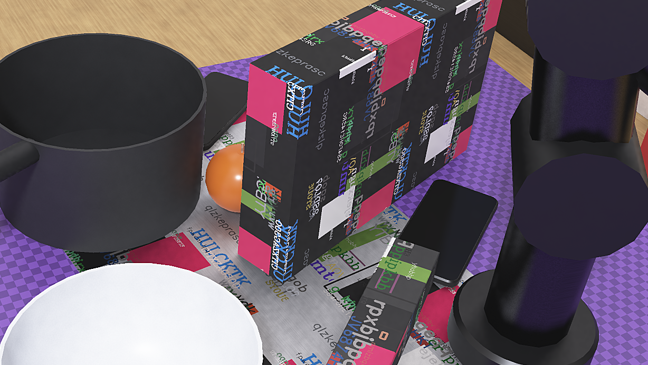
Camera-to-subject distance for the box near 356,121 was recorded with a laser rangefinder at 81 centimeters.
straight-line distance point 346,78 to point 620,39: 24.6 centimeters
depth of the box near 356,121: 81 centimeters
